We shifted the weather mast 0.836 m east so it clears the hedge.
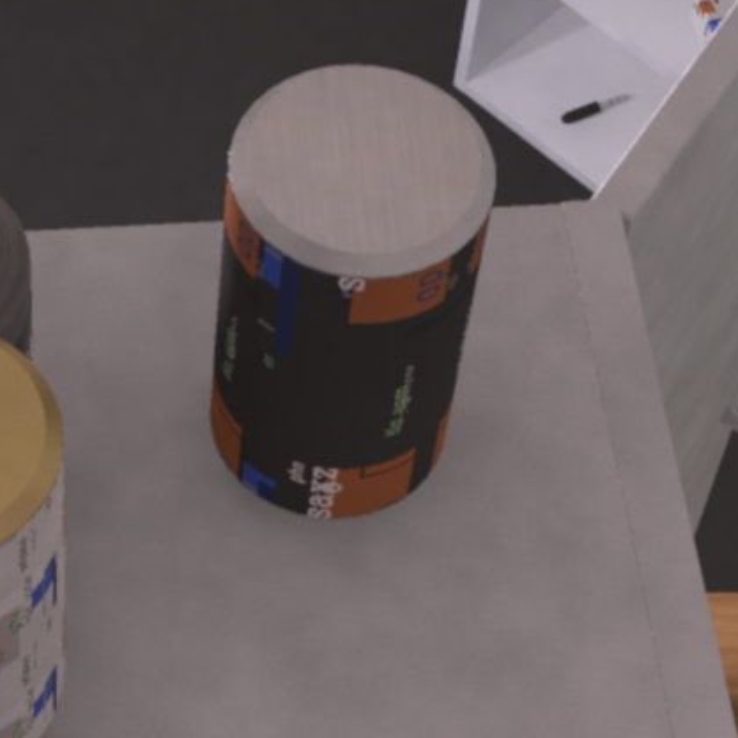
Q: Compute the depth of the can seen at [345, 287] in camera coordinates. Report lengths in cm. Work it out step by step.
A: Actual span ≈ 6.4 cm
Endpoints: (221, 282), (471, 302)
Apparent span = √((471 − 221)² + (302 − 282)²) = 251 px
Focal length ≈ 2810 px
Depth = focal length × actual span / apparent span = 2810 × 6.4 / 251 = 71.6 cm
